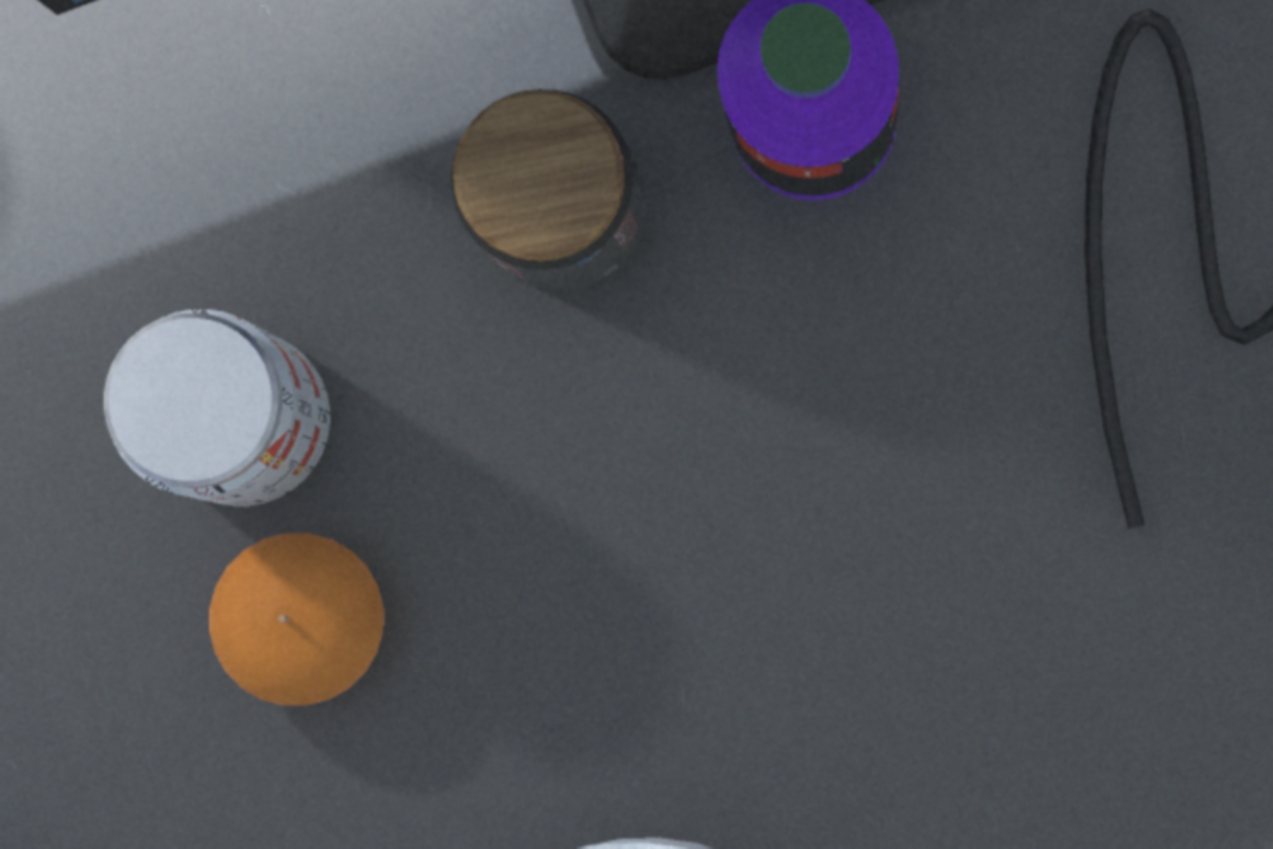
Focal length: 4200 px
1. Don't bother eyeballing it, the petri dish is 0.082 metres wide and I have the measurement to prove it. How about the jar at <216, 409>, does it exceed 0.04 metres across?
Yes
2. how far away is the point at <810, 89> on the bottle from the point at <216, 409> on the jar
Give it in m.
0.24
